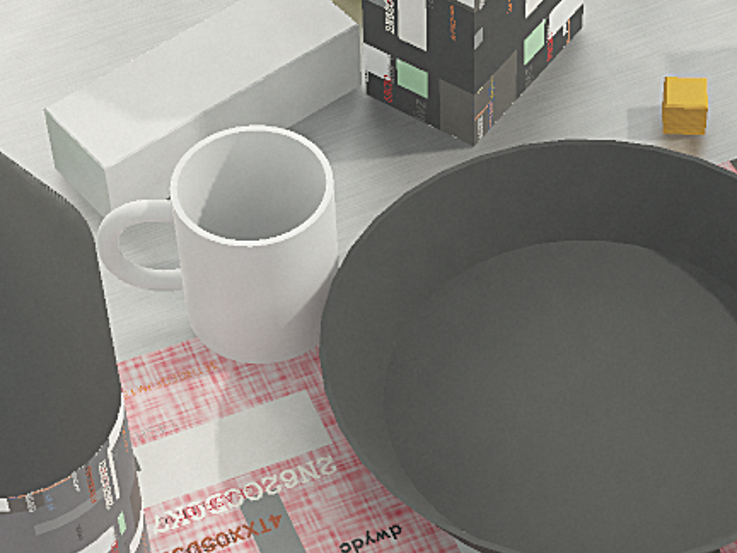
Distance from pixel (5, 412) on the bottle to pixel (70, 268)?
approximately 6 centimetres
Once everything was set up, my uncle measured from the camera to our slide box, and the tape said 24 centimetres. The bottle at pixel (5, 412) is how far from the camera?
approximately 85 centimetres
